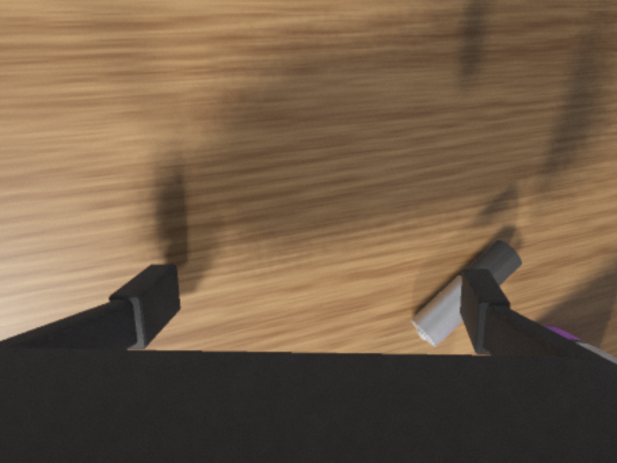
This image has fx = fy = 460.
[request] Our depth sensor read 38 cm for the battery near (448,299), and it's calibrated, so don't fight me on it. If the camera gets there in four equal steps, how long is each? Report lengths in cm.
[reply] 9.5 centimeters
